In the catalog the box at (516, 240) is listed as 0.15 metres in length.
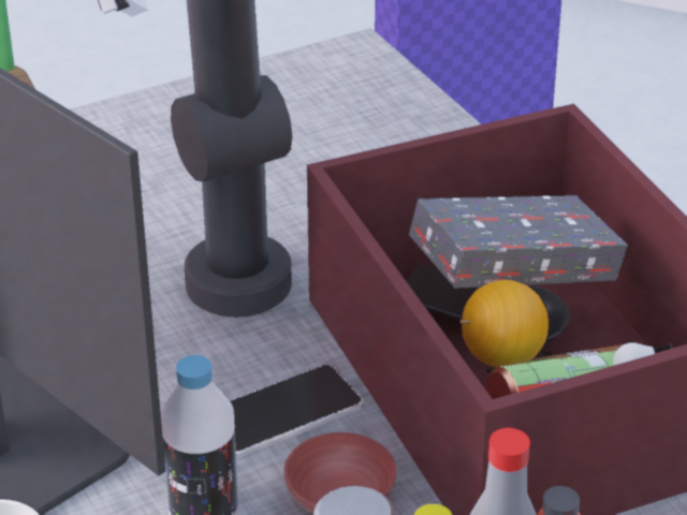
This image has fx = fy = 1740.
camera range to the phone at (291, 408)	1.29 metres
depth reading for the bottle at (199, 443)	1.14 metres
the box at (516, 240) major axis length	0.15 metres
